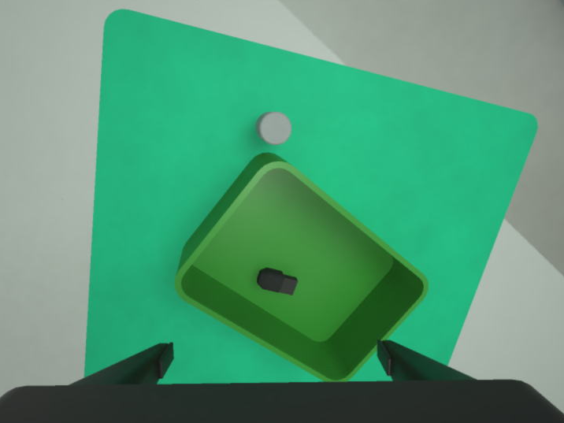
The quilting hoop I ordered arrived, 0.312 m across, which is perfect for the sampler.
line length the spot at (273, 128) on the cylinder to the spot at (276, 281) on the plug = 0.142 m.
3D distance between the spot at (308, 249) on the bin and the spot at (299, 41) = 0.188 m.
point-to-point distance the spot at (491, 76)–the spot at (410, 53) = 0.336 m.
